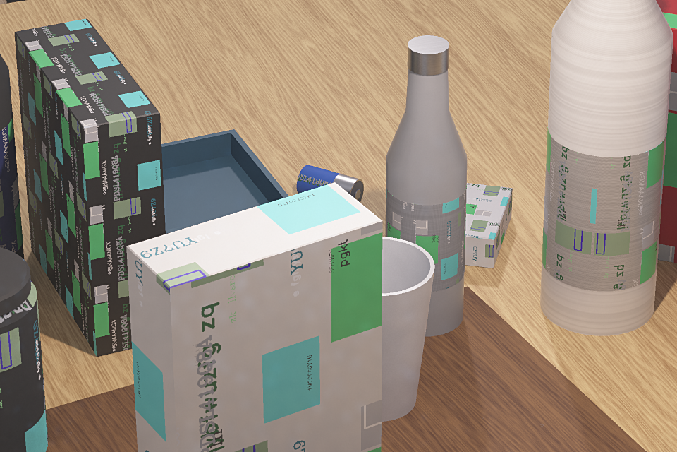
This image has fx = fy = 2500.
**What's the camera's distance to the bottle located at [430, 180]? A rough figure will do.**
1.8 meters.

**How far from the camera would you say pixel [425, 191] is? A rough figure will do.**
1.8 meters.

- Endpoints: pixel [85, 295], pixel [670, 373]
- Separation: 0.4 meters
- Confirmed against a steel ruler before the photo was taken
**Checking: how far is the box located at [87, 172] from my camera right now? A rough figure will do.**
1.6 meters.

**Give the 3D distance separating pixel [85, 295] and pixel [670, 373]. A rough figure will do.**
0.4 meters.

